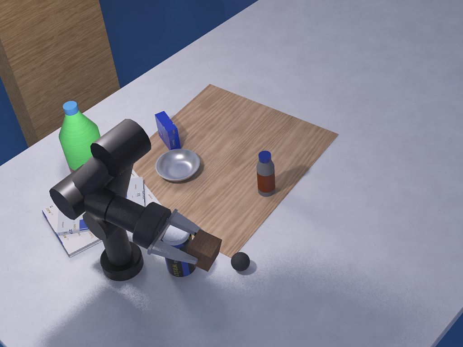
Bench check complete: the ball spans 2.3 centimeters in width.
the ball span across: 2.3 centimeters
